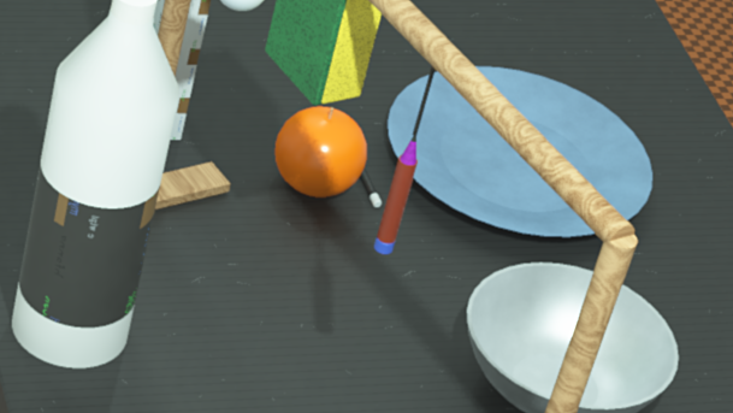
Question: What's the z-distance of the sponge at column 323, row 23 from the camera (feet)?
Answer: 6.5 feet.

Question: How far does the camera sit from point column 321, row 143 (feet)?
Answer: 7.4 feet.

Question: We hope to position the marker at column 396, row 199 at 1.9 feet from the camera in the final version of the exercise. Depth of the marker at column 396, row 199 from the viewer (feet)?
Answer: 6.3 feet.

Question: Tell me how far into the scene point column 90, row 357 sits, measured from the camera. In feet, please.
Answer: 6.8 feet.

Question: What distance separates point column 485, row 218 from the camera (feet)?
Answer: 7.6 feet.

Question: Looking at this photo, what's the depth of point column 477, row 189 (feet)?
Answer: 7.7 feet.

